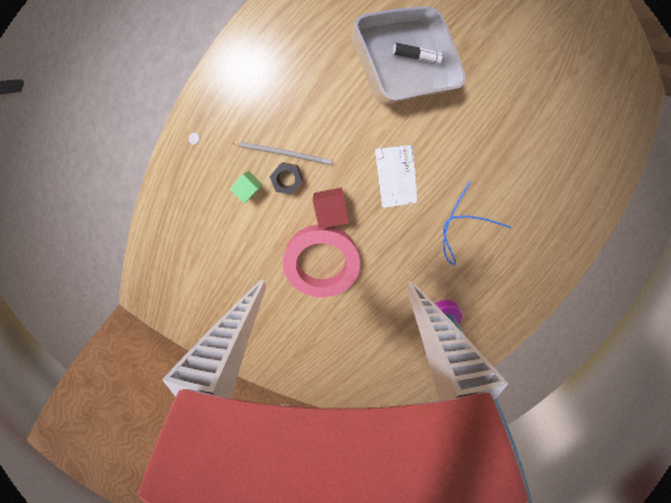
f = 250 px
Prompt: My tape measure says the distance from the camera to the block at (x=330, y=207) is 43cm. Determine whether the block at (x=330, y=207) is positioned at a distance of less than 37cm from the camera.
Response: Nope

